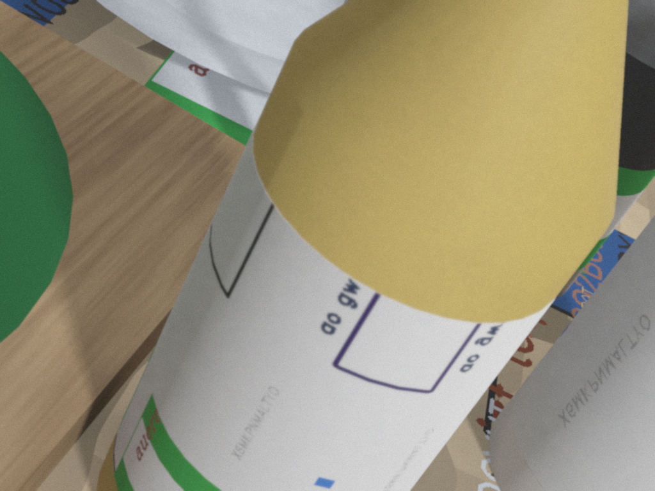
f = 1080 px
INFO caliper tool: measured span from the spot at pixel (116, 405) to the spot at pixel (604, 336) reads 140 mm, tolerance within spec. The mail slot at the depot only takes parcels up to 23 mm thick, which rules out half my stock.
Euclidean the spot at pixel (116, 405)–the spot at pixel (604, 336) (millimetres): 140
